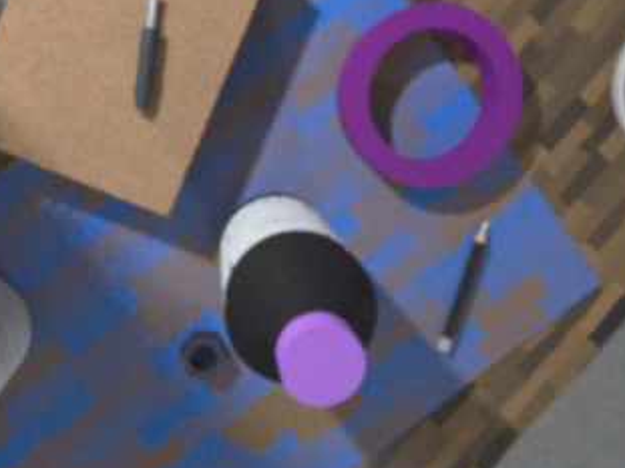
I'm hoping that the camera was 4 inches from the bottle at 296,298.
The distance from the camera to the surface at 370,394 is 17 inches.
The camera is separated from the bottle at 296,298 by 10 inches.
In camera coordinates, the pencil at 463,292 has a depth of 17 inches.
